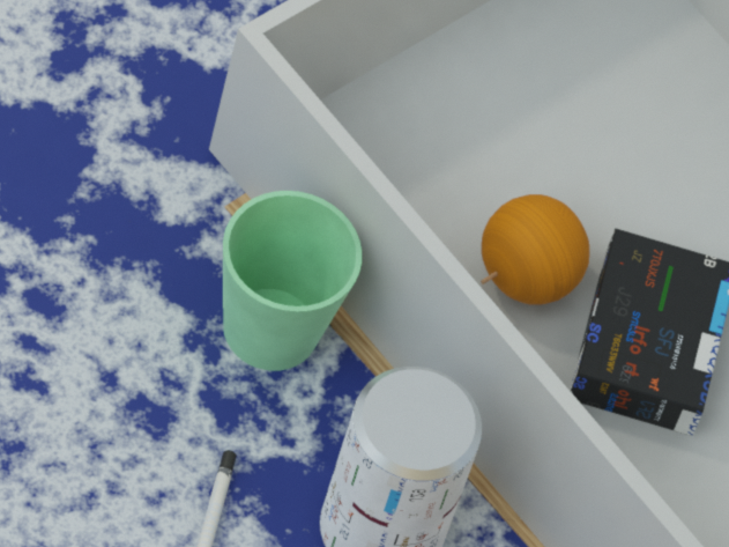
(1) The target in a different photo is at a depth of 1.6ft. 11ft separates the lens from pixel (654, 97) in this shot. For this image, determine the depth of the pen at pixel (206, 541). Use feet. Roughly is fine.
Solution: 10ft
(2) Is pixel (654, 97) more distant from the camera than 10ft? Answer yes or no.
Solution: yes
